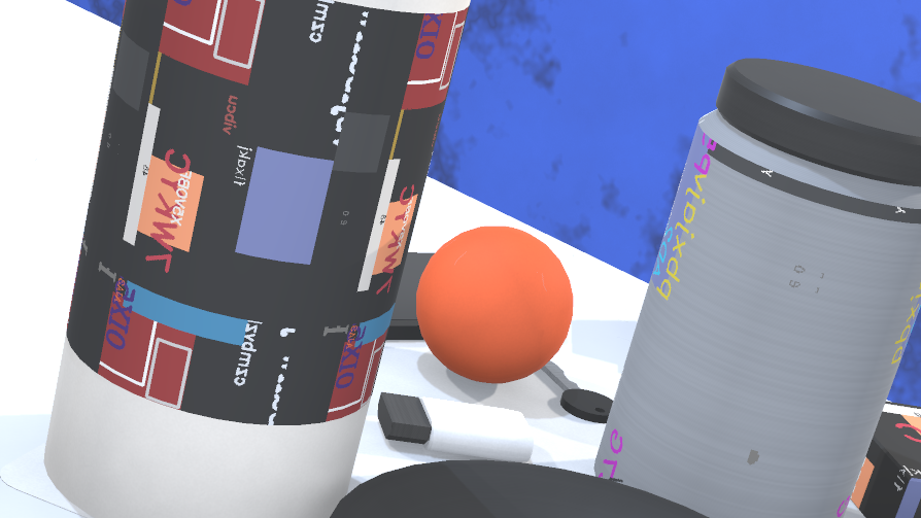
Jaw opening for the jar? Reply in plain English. Measured across, the jar comes to 81 mm.
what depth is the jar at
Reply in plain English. The range from the camera to the jar is 540 mm.
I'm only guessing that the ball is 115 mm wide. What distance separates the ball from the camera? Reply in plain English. The camera is separated from the ball by 632 mm.
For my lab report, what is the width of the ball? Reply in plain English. The true width of the ball is 55 mm.
